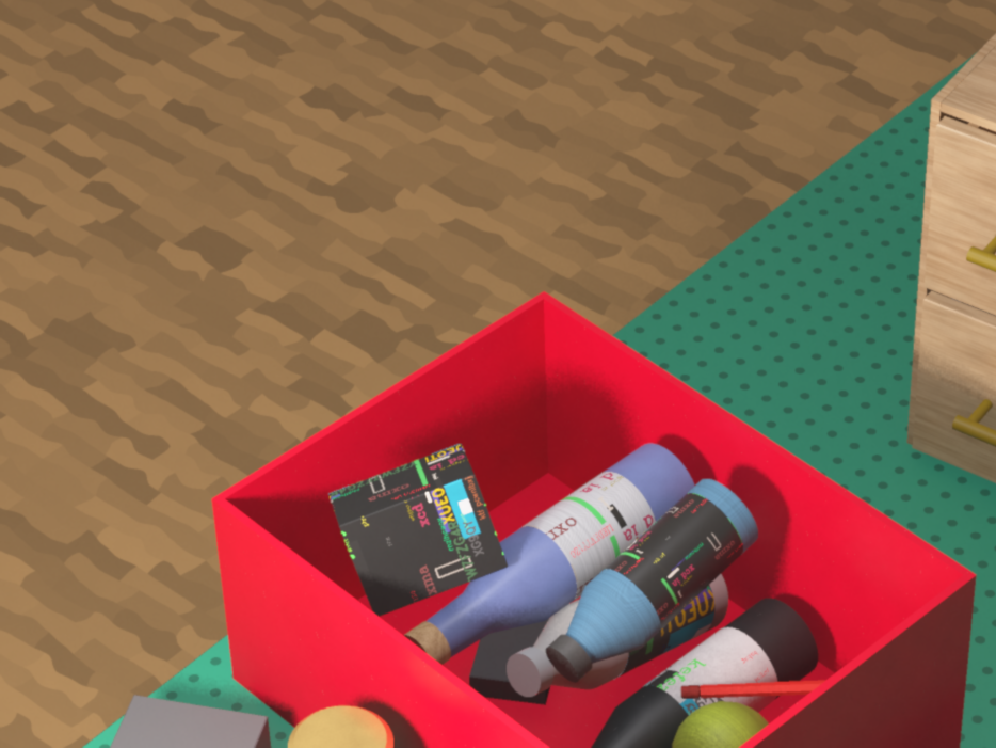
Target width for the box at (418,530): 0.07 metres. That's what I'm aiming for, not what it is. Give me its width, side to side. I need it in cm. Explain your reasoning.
Distance from the camera ≈ 206.1 cm
Endpoints: (351, 556), (485, 504)
Size in pixels = √((485 − 351)² + (556 − 504)²) = 144 px
Focal length ≈ 3200 px
Physical size = distance from the camera × size in pixels ÷ focal length = 206.1 × 144 ÷ 3200 = 9.3 cm
